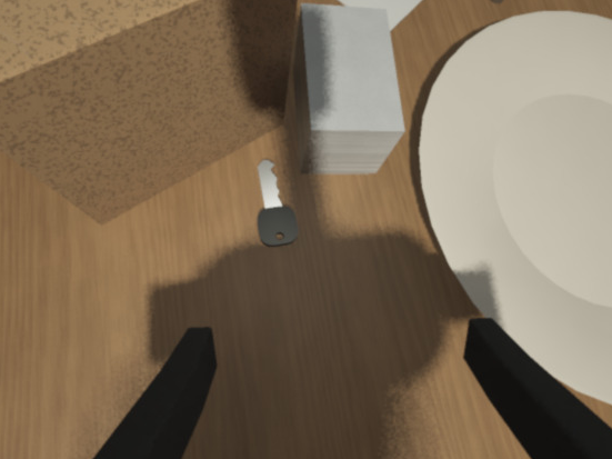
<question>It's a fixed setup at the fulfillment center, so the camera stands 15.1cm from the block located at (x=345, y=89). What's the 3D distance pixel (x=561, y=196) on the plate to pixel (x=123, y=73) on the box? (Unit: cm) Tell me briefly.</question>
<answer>Straight line: 20.5cm.</answer>
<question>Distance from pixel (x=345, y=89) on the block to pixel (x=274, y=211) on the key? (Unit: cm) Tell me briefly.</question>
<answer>6cm</answer>
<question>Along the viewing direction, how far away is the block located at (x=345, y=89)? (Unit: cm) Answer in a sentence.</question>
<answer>The camera is 15.1cm from the block located at (x=345, y=89).</answer>
